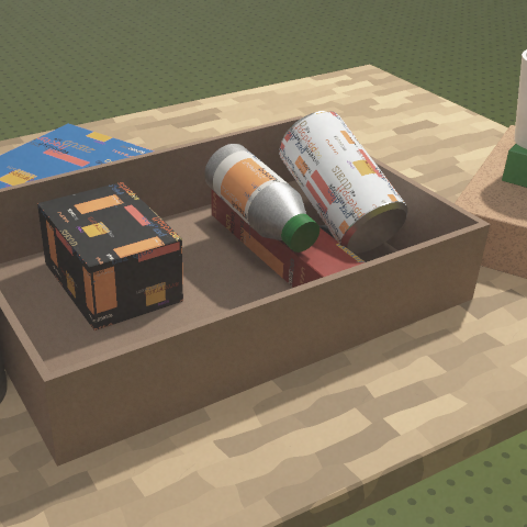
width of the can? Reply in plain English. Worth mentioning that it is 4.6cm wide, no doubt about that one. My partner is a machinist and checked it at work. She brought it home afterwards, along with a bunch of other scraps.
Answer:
4.6cm
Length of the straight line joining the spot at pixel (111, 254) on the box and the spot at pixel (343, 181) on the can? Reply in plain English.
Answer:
It comes to 15cm.
